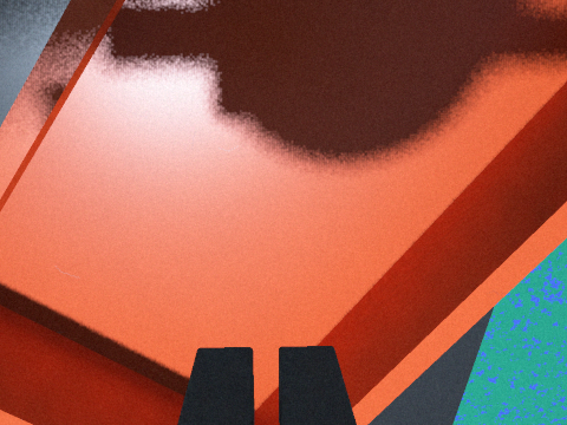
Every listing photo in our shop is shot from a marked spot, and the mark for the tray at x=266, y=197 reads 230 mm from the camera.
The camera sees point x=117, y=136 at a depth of 217 mm.
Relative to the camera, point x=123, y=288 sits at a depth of 246 mm.
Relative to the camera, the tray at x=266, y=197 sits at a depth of 230 mm.
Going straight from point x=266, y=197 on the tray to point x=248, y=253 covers 23 mm.
